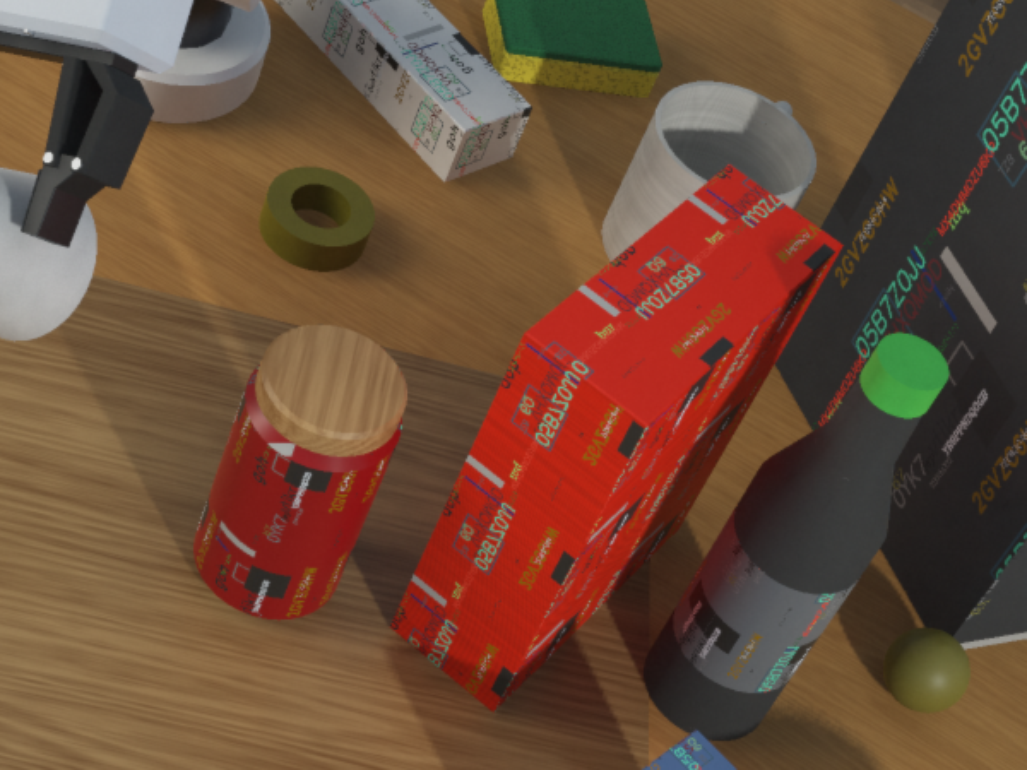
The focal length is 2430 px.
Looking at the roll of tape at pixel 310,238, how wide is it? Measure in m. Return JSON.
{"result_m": 0.056}
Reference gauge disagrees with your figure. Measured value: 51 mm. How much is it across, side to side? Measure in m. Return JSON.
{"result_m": 0.051}
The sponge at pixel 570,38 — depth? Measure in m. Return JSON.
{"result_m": 1.254}
